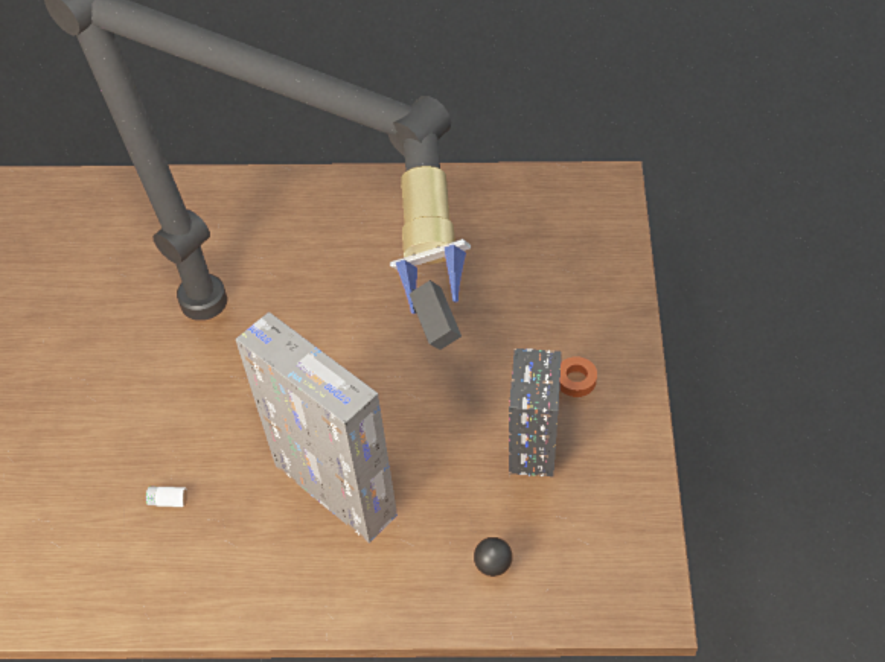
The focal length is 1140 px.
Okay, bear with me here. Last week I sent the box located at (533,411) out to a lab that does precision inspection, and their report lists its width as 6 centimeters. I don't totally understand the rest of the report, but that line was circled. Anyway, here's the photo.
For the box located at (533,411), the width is 6 centimeters.
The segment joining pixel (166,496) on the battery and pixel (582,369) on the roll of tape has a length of 61 centimeters.
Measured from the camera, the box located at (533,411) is 145 centimeters away.
